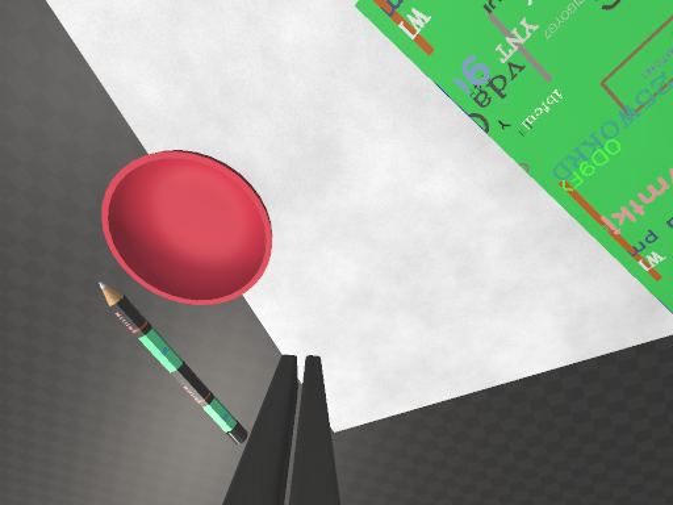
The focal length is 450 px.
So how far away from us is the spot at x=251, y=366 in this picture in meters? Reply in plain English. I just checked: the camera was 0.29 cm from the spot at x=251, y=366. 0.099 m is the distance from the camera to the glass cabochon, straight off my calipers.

It looks closer to 0.287 m, so I'd double-check that 0.29 cm.

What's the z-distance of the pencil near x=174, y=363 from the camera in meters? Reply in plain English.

0.277 m or so.

